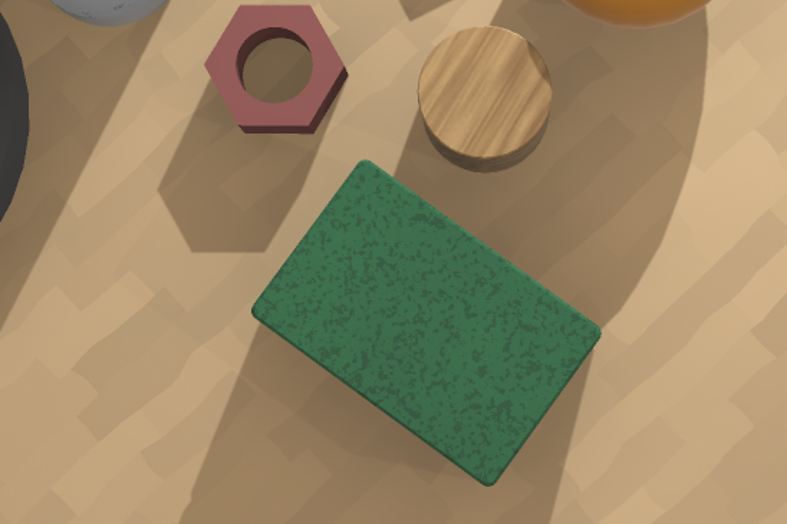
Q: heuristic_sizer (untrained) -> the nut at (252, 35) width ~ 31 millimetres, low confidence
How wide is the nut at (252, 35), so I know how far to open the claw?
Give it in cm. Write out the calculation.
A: Distance from the camera ≈ 72.4 cm
Endpoints: (224, 98), (329, 39)
Apparent size = √((329 - 224)² + (98 - 39)²) = 120 px
Focal length ≈ 2290 px
Physical size = distance from the camera · apparent size / focal length = 72.4 · 120 / 2290 = 3.8 cm
